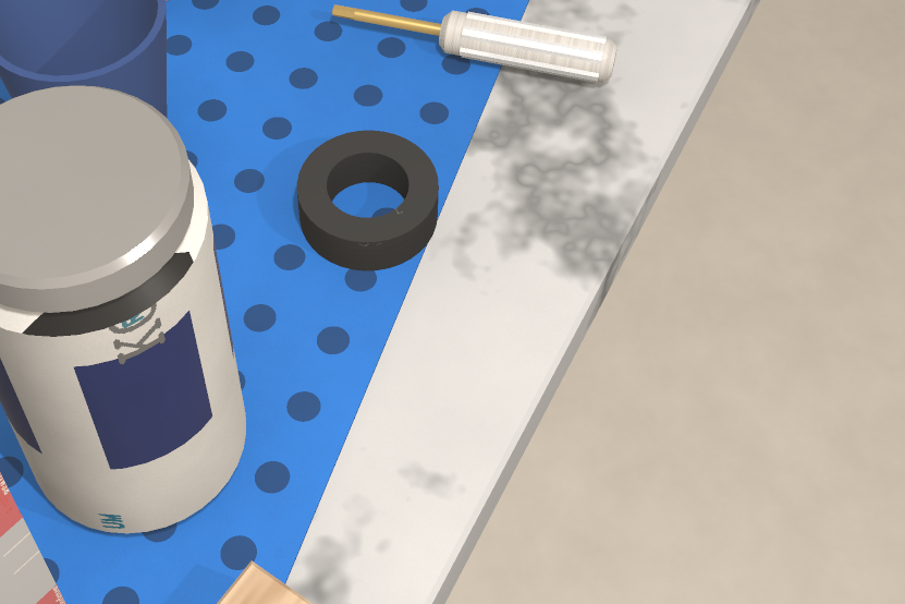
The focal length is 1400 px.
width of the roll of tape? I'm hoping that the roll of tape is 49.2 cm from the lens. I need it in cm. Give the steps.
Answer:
Depth ~ 53.9 cm
Opposite edges: (298, 201), (437, 201)
Size in the image = 437 - 298 = 139 px
Real size = depth * size in the image / focal length = 53.9 * 139 / 1400 = 5.4 cm
